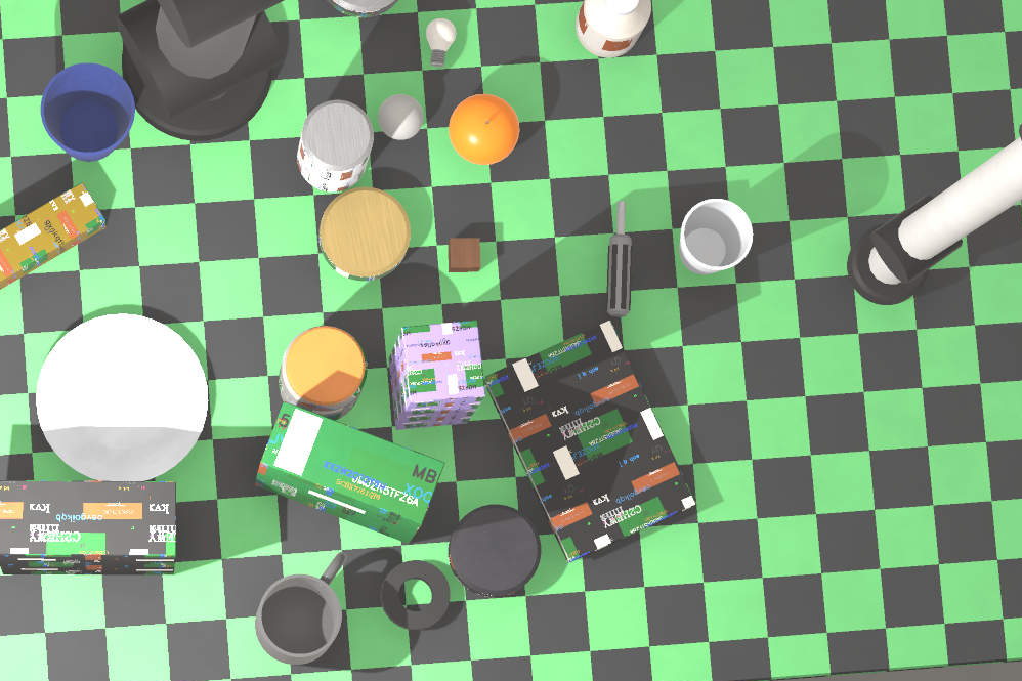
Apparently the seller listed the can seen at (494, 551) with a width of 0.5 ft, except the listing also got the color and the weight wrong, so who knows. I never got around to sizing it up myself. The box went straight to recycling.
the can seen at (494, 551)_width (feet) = 0.3
